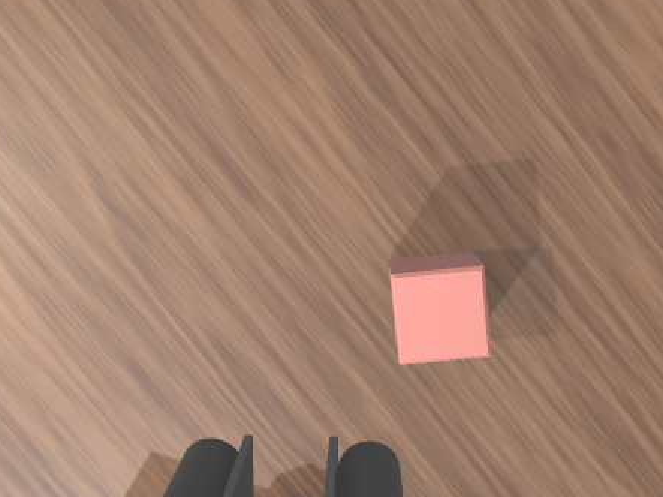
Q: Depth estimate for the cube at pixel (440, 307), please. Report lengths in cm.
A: Approximately 22.4 centimetres.
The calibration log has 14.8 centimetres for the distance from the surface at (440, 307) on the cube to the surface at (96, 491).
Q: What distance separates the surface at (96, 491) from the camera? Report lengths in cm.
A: Approximately 28.5 centimetres.
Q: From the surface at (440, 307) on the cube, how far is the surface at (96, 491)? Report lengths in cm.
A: 14.8 centimetres.
